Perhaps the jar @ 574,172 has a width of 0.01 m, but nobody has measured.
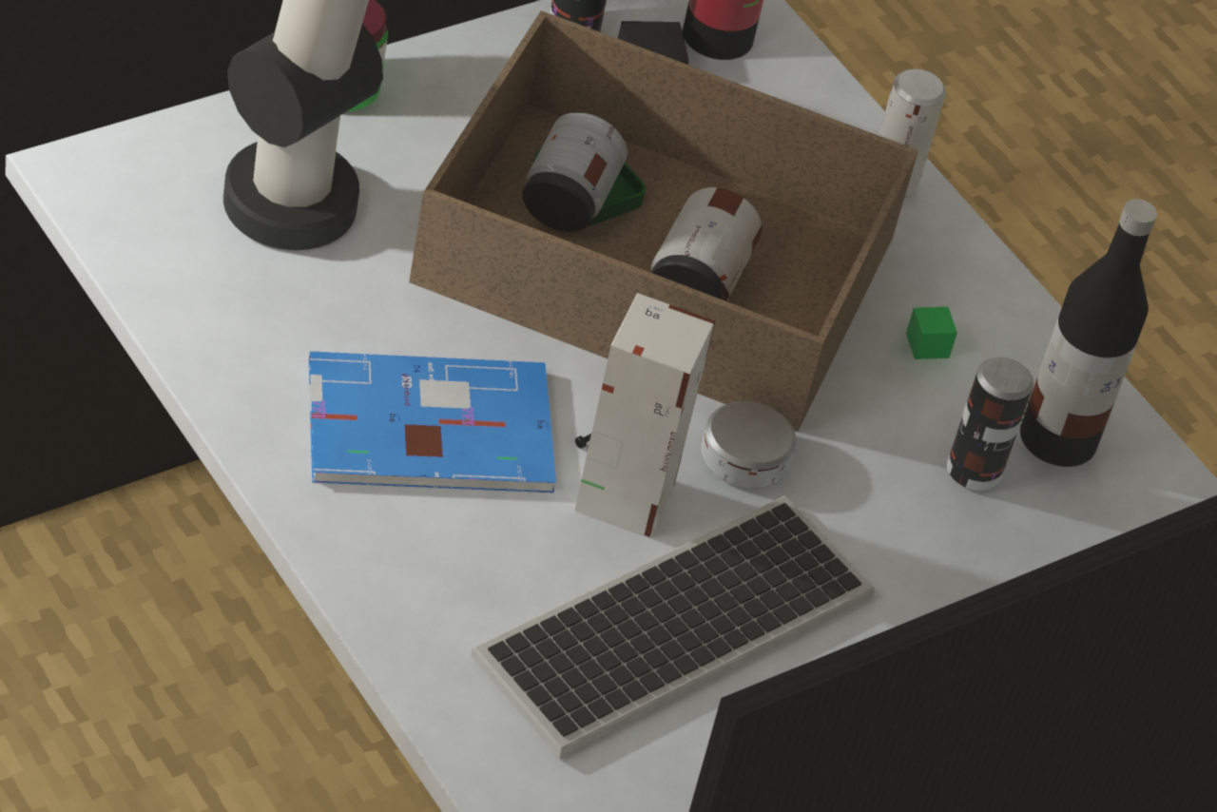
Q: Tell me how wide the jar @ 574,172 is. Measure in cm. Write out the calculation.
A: Distance from the camera: about 339.1 cm
Endpoints: (539, 153), (609, 190)
Span in pixels = sqrt((609 - 539)^2 + (190 - 153)^2) = 79 px
Focal length: about 3520 px
Real span = distance from the camera * span in pixels / focal length = 339.1 * 79 / 3520 = 7.6 cm
